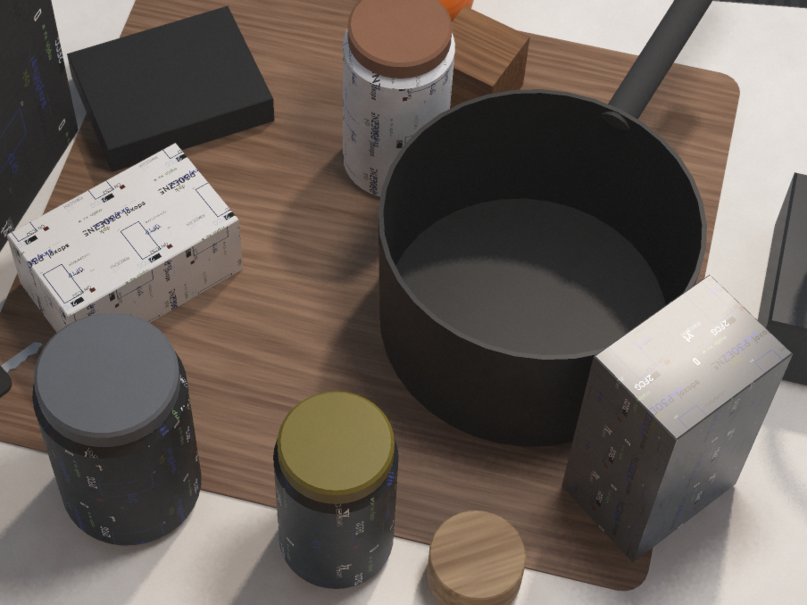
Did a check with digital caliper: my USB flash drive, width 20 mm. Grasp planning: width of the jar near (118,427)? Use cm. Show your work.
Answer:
Distance from the camera ~ 98.3 cm
Endpoints: (48, 451), (190, 406)
Apparent size = sqrt((190 - 48)**2 + (451 - 406)**2) = 149 px
Focal length ~ 1750 px
Physical size = distance from the camera * apparent size / focal length = 98.3 * 149 / 1750 = 8.4 cm
